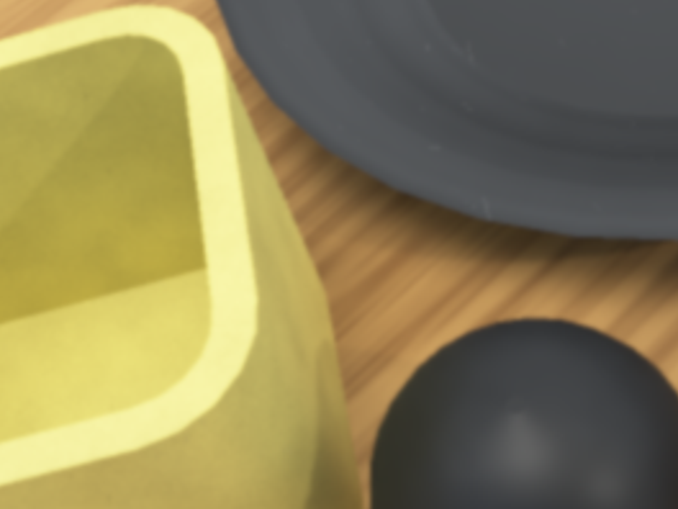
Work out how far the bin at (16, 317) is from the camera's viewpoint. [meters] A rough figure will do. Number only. 0.3
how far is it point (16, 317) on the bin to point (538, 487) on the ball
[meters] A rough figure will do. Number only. 0.15
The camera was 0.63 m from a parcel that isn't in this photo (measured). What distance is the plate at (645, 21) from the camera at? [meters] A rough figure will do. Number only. 0.31
